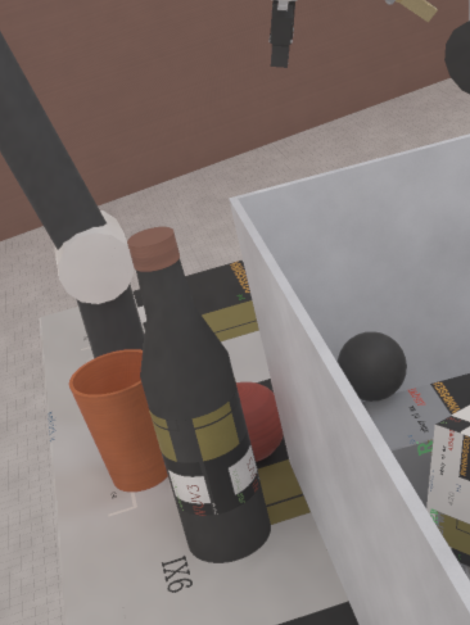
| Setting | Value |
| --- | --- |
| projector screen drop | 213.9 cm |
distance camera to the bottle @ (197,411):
67.3 cm.
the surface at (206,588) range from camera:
70.6 cm.
